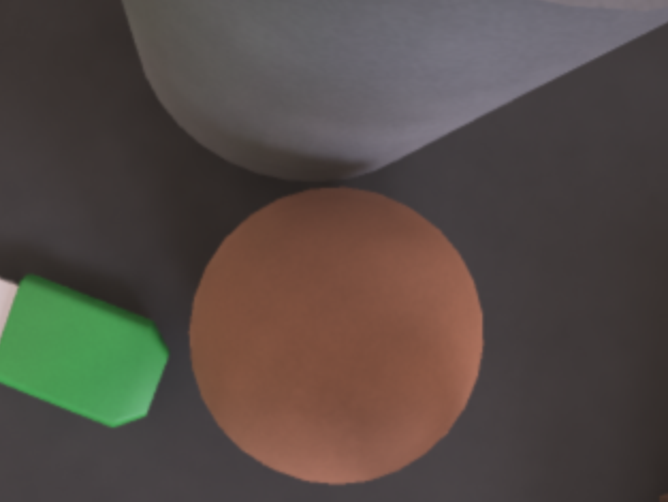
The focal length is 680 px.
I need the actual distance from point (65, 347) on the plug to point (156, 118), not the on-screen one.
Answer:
Roughly 2.2 inches
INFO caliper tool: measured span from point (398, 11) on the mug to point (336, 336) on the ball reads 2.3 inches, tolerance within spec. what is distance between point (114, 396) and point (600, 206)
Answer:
Roughly 5.1 inches
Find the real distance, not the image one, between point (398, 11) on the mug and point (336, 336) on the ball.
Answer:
2.3 inches
